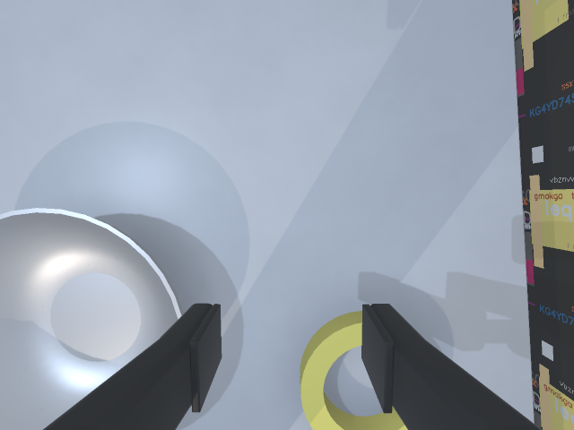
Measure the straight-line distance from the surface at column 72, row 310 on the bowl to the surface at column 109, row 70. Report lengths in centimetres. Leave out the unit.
20.4
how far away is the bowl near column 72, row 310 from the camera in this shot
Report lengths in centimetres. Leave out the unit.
26.1
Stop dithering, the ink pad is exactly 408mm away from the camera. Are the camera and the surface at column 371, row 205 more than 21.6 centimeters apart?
yes
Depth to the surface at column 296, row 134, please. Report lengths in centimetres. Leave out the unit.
25.6
